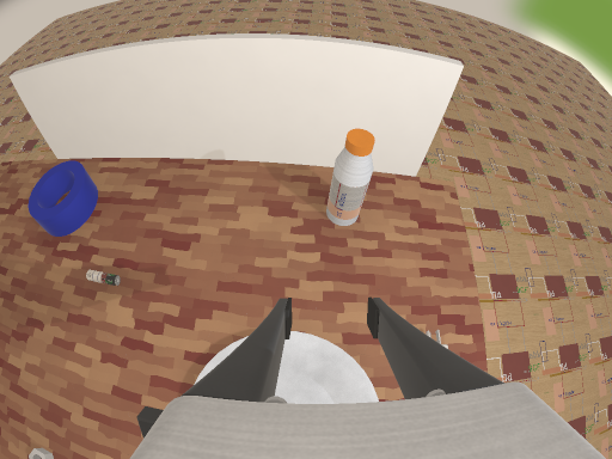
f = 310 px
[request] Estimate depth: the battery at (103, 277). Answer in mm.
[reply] 336
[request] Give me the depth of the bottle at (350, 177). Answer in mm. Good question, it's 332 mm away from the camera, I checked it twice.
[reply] 332
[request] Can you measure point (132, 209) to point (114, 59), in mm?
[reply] 314
